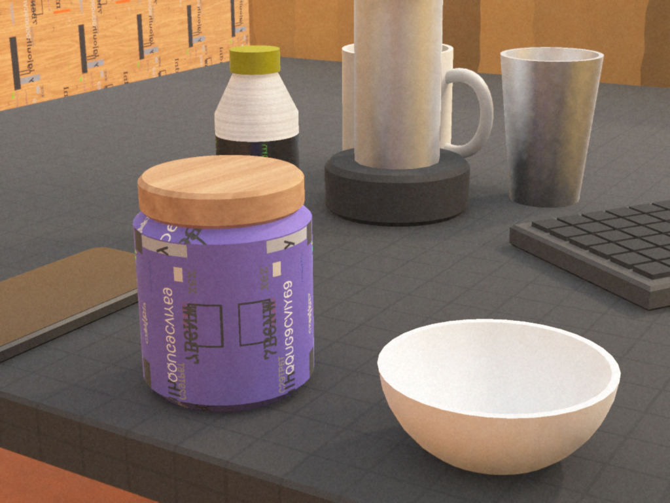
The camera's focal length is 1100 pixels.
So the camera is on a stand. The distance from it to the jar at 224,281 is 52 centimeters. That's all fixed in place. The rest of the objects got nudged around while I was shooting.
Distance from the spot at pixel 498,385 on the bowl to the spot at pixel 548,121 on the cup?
37.7 centimeters

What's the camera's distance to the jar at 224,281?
52 centimeters

